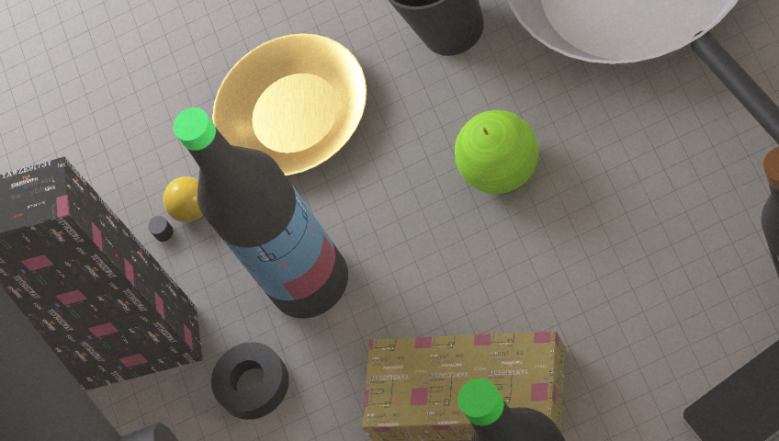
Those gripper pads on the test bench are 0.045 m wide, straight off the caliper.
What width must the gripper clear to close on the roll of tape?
0.07 m
